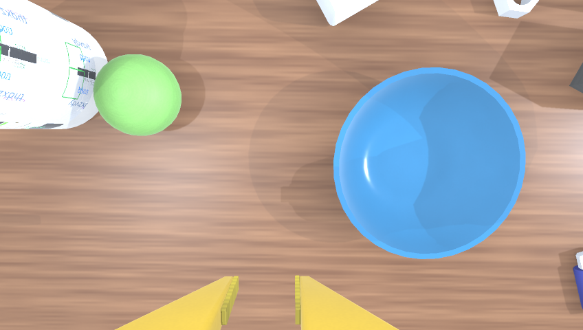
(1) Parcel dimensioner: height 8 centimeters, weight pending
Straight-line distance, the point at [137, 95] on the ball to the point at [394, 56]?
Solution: Straight line: 14 centimeters.
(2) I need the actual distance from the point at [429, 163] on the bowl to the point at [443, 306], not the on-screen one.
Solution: That's roughly 9 centimeters.
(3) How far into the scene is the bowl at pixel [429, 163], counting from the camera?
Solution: 20 centimeters from the camera.
